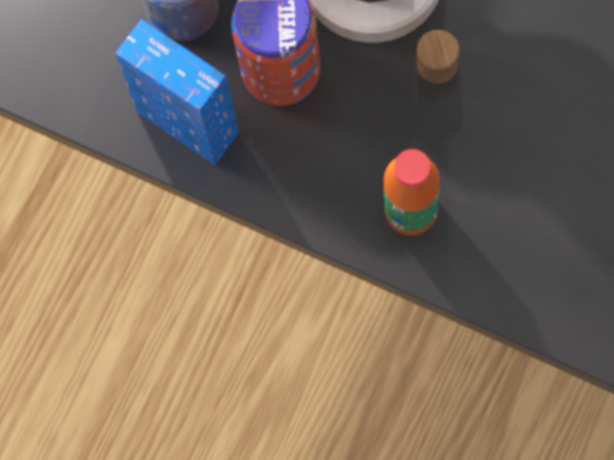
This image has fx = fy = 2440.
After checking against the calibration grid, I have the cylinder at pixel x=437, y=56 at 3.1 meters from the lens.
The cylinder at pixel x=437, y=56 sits 3.1 meters from the camera.
